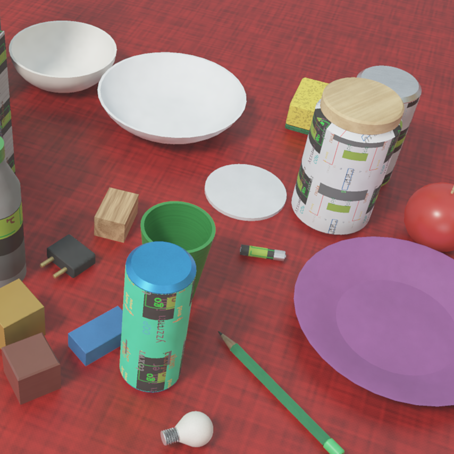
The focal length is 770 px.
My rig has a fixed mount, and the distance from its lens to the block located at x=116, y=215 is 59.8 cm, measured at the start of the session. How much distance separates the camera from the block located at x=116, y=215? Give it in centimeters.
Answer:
59.8 cm
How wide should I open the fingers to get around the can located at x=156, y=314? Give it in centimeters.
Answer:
4 cm
